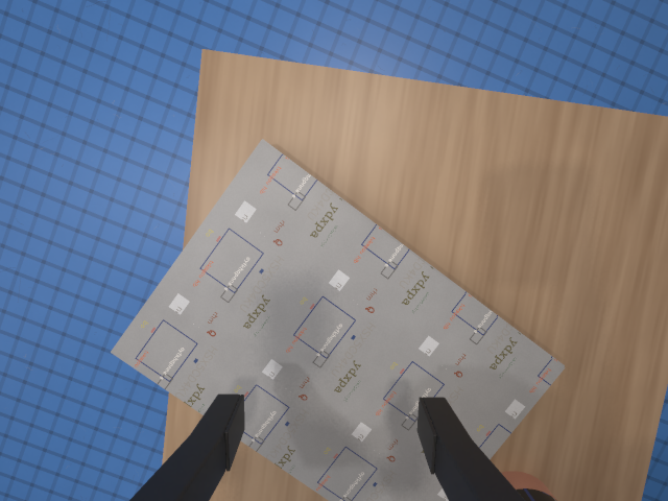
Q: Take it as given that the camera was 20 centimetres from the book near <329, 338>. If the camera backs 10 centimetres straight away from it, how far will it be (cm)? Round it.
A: 30 centimetres
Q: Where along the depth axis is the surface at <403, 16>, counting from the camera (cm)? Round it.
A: 20 centimetres
